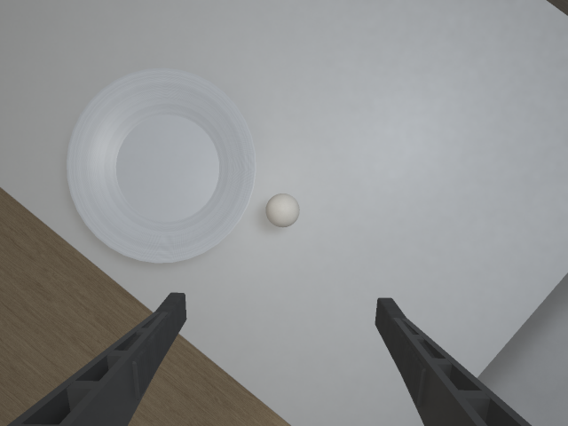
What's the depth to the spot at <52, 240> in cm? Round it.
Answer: 130
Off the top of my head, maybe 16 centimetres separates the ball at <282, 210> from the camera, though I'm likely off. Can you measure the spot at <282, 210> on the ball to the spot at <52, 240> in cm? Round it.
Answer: 145
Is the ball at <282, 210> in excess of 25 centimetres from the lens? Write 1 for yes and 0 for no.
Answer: 1
